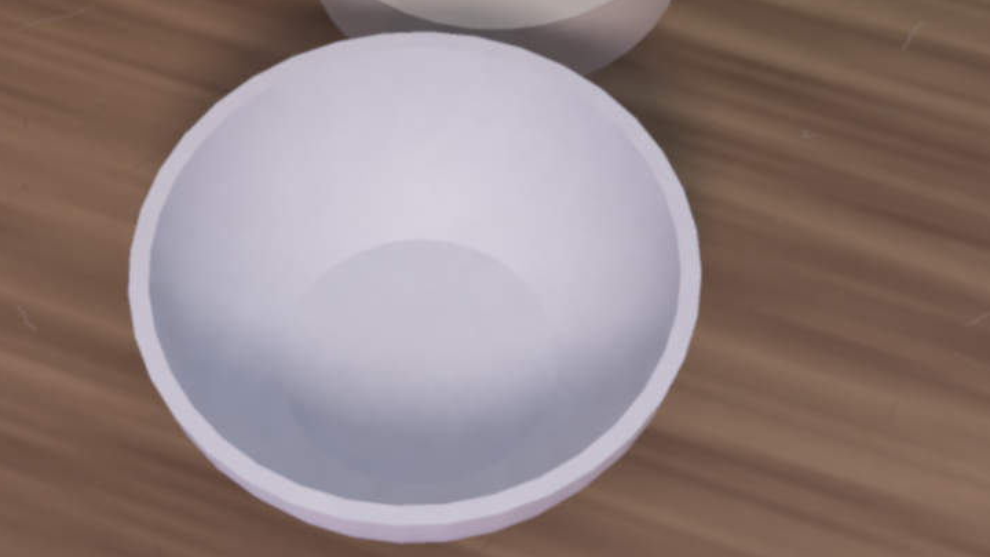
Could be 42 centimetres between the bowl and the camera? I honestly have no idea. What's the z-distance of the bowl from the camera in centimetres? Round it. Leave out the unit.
40
